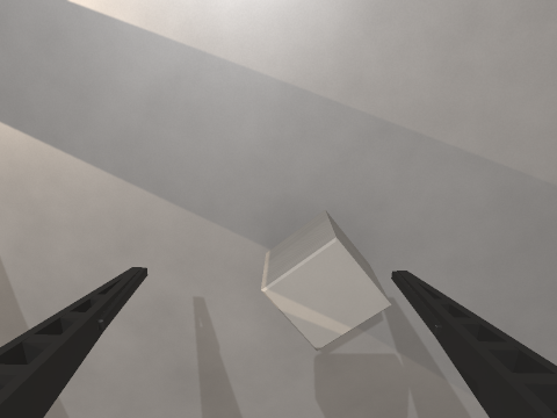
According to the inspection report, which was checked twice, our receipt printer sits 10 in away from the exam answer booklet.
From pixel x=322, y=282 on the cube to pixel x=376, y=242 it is 2.3 in.
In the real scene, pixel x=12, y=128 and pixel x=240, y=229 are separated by 5.7 in, point to point.
